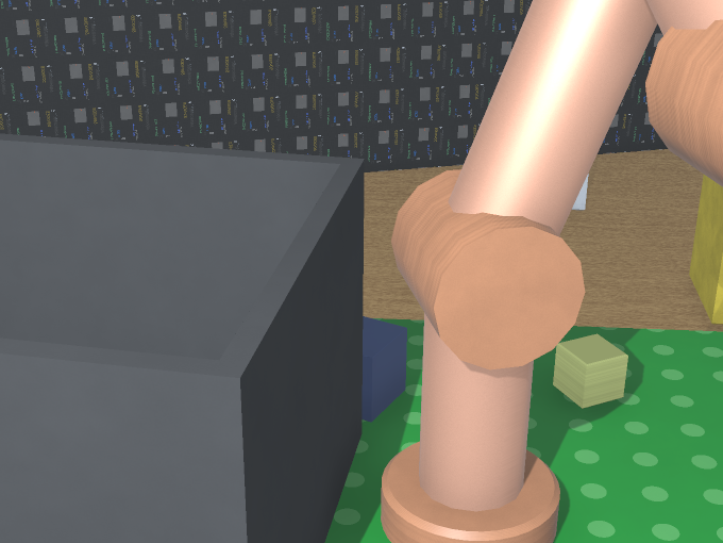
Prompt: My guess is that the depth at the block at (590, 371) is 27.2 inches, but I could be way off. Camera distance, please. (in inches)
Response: 34.5 inches.

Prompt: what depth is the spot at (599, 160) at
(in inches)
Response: 168.7 inches.

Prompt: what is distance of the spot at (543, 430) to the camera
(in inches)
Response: 33.9 inches.

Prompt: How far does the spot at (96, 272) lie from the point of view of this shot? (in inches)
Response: 32.4 inches.

